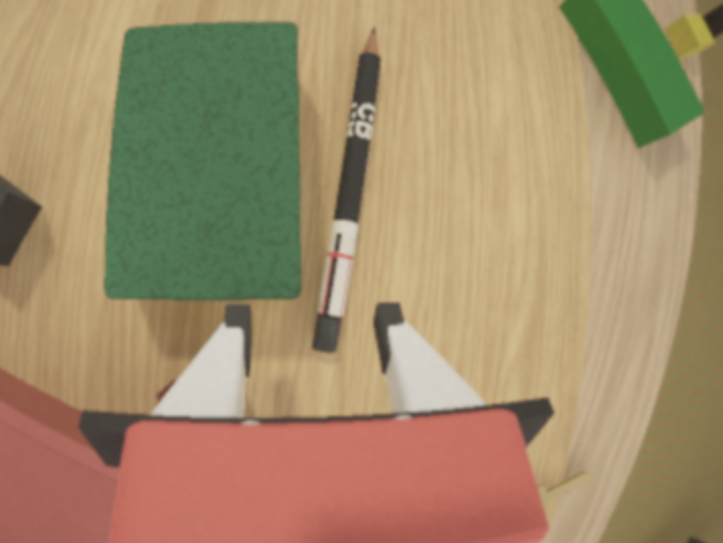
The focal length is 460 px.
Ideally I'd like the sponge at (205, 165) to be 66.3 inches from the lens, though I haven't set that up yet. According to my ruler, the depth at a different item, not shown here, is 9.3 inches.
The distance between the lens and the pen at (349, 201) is 7.2 inches.
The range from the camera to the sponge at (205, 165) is 5.7 inches.
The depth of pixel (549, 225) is 8.4 inches.
